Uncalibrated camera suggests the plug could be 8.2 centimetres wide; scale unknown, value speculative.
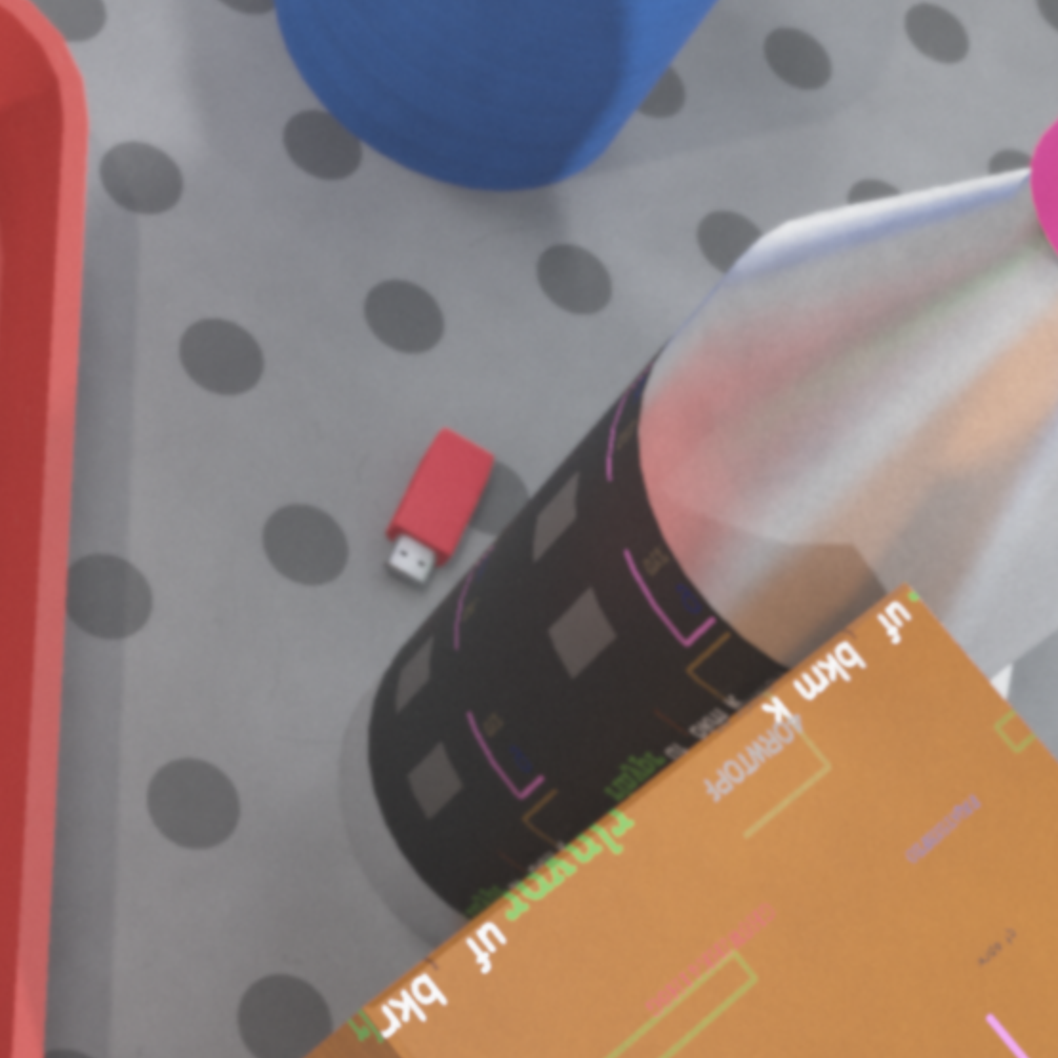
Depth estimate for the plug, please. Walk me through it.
True size ~ 1.2 cm
Edge pixels: (404, 493), (466, 524)
Apparent size = sqrt((466 - 404)**2 + (524 - 493)**2) = 69 px
Focal length ~ 2690 px
Depth = focal length * true size / apparent size = 2690 * 1.2 / 69 = 46.8 cm
